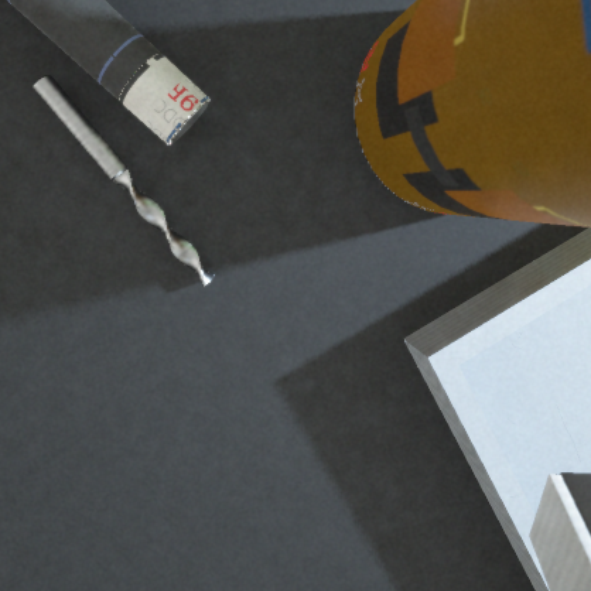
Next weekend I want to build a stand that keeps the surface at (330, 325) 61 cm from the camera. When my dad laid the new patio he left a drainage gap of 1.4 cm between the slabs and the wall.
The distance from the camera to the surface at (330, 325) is 14.8 cm.
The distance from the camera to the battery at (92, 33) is 11.4 cm.
